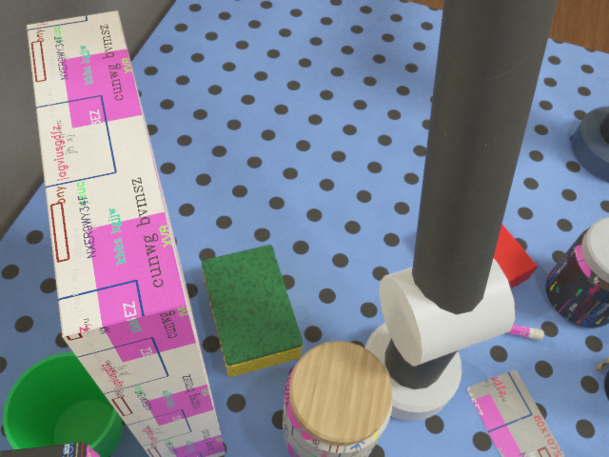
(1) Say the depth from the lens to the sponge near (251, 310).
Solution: 56.6 centimetres
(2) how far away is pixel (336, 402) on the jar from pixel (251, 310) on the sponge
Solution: 14.9 centimetres
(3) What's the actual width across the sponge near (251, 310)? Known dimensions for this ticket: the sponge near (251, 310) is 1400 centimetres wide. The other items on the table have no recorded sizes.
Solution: It looks closer to 7.1 centimetres, so I'd double-check that 1400 centimetres.
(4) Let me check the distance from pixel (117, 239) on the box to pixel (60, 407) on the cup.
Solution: 30.6 centimetres
